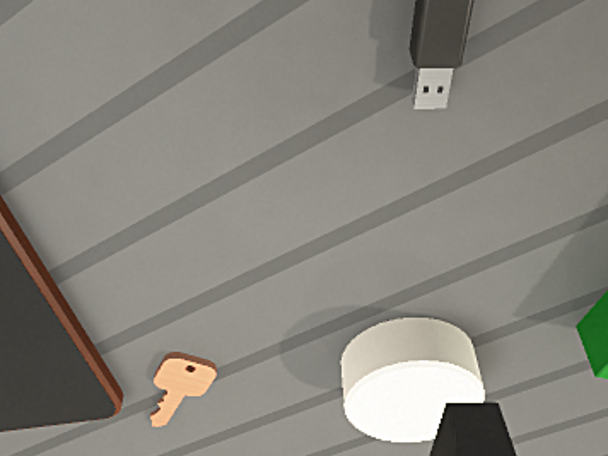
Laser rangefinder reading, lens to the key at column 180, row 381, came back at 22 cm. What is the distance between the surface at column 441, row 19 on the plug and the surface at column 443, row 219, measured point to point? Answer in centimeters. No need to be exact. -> It comes to 6 cm.
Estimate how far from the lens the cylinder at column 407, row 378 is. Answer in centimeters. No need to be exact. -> Depth: 20 cm.
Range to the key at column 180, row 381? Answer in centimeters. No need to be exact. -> Depth: 22 cm.
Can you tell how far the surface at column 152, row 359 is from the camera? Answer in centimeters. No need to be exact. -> That's 22 cm.
